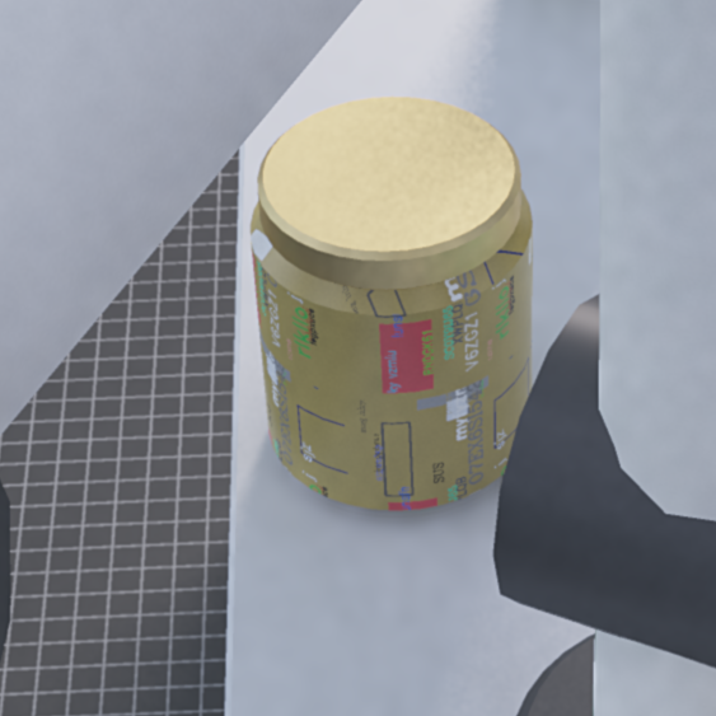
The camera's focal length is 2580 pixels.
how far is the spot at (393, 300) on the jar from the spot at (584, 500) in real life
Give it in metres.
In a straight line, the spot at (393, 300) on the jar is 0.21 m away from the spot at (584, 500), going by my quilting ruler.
0.21 m.
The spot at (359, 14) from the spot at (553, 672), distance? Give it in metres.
Approximately 0.49 m.
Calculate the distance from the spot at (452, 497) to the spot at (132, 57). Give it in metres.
Approximately 0.636 m.
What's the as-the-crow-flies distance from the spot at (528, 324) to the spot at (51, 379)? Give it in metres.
Approximately 1.518 m.
